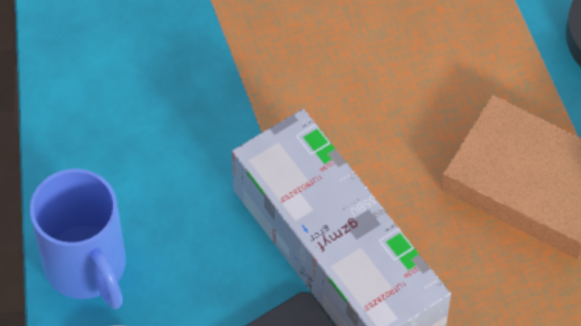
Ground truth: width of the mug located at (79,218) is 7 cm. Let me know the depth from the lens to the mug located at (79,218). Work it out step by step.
True size ≈ 7.0 cm (from the question)
Edges: (38, 247), (121, 234)
Apparent size = √((121 − 38)² + (247 − 234)²) = 84 px
Focal length ≈ 2130 px
Distance = focal length × true size ÷ apparent size = 2130 × 7.0 ÷ 84 = 177.5 cm
